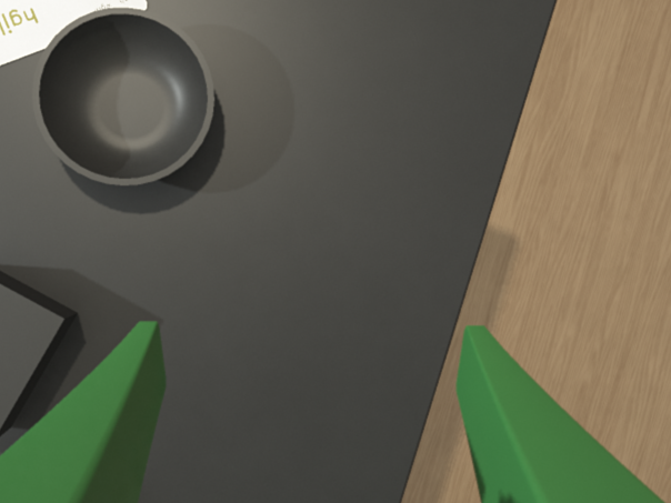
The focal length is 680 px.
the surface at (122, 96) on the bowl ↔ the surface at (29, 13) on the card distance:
6 cm
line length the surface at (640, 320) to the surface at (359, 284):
83.7 cm
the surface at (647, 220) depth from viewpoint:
105.6 cm
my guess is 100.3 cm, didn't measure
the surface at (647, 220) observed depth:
105.6 cm
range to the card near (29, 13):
32.5 cm
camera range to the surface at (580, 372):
104 cm
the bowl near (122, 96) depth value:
32.9 cm
